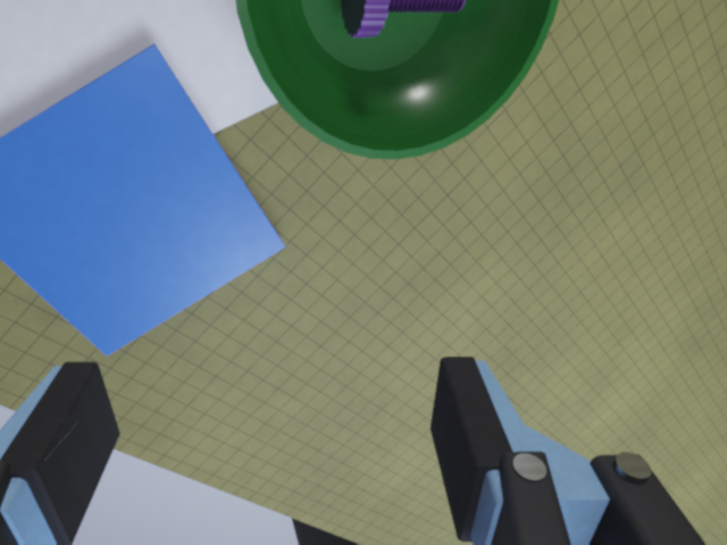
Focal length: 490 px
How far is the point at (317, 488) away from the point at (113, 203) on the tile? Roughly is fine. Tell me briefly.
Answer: ~20 centimetres
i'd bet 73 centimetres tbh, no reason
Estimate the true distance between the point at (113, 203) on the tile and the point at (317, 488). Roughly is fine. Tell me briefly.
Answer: They're about 20 centimetres apart.
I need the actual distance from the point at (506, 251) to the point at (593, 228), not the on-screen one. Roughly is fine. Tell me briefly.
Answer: My estimate is 5 centimetres.
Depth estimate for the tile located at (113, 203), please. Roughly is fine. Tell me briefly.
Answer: It's roughly 16 centimetres from the lens.
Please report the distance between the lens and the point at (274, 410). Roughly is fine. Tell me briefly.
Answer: It's about 24 centimetres away.
